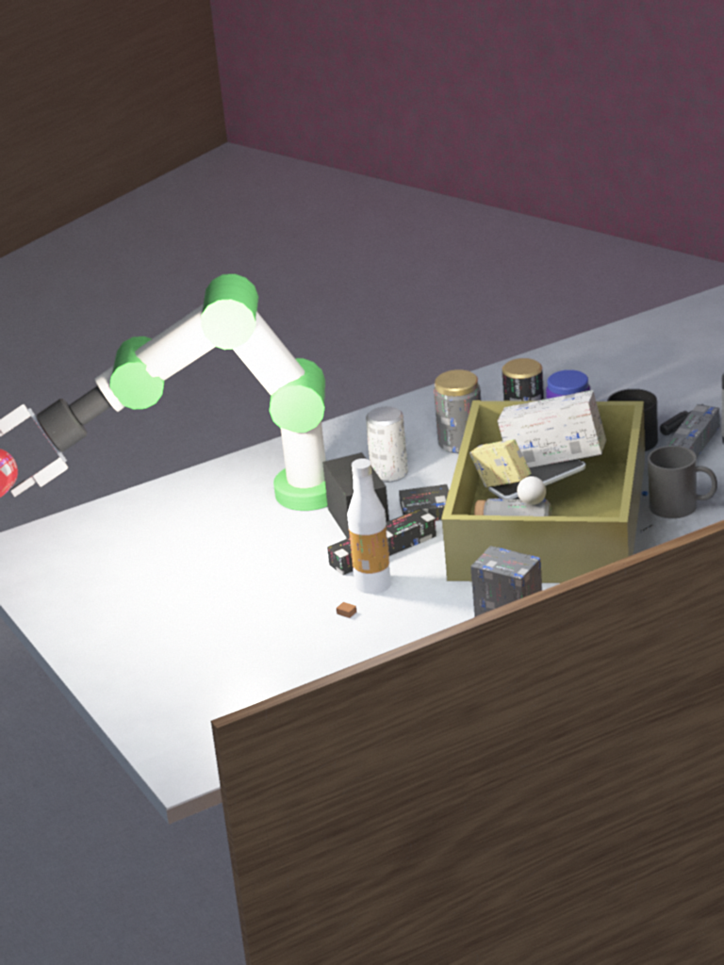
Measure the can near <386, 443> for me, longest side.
roughly 13cm

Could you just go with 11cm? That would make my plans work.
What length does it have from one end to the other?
roughly 13cm

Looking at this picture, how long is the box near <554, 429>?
roughly 17cm

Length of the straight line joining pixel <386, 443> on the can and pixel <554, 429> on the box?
roughly 31cm

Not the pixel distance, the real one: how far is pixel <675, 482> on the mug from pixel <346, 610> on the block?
roughly 61cm

